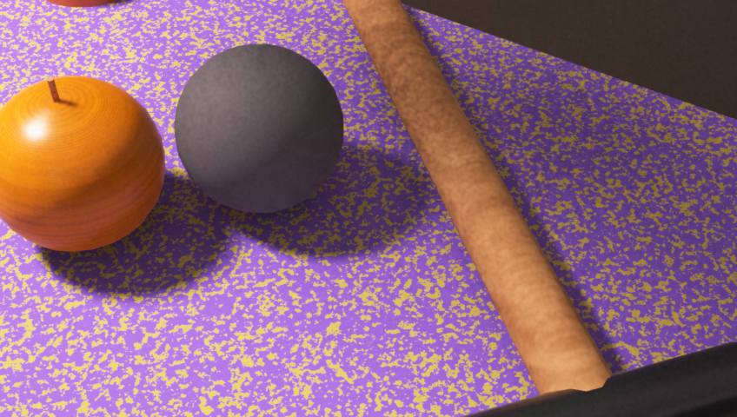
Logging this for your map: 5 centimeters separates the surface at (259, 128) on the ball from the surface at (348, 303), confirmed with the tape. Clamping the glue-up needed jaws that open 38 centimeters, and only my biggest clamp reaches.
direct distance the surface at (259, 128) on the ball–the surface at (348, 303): 5 centimeters.
